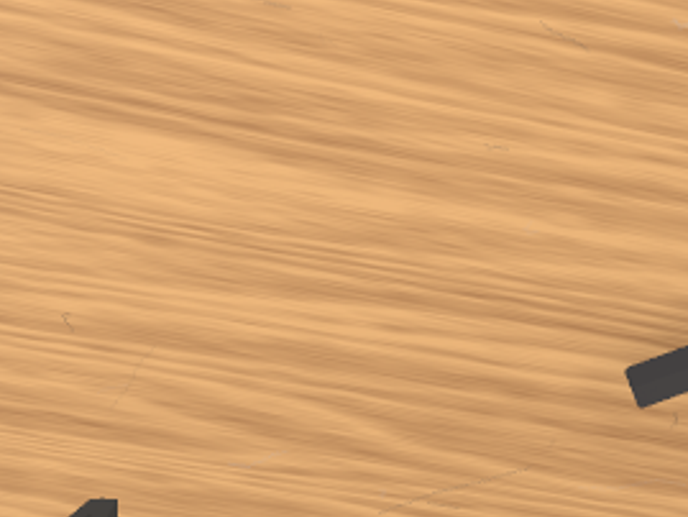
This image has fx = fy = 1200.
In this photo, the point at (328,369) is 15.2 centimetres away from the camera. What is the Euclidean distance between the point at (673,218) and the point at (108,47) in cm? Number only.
6.9

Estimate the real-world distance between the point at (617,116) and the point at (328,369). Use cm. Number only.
4.7

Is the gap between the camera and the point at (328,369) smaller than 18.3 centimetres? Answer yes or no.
yes

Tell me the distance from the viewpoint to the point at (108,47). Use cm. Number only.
13.8

